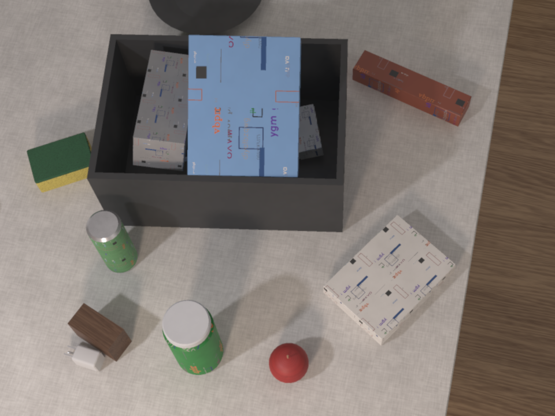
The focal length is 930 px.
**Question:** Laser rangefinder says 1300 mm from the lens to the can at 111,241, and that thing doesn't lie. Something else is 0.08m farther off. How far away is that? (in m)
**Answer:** 1.38

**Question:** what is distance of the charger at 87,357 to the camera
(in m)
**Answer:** 1.32

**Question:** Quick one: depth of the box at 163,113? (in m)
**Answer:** 1.31

